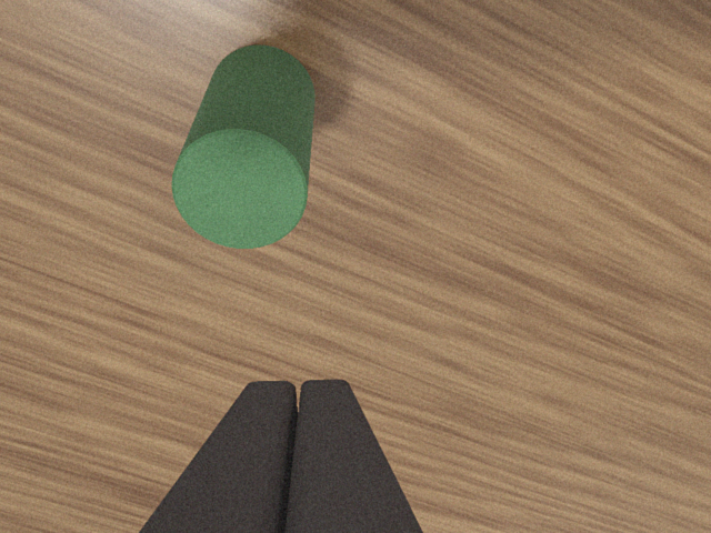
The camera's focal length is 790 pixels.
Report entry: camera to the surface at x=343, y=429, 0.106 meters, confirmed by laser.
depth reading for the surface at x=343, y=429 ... 0.106 meters
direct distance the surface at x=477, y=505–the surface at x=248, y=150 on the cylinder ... 0.257 meters
